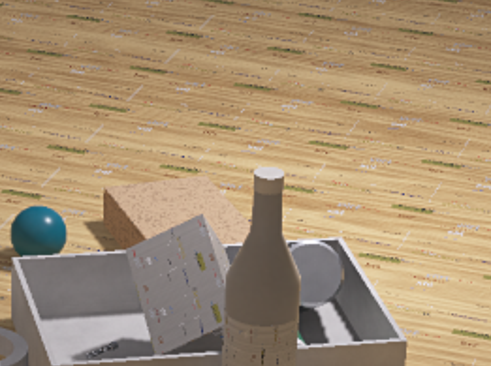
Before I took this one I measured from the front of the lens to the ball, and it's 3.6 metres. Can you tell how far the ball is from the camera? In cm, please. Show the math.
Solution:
Distance ~ 360.0 cm, as given
Answer: 360.0 cm
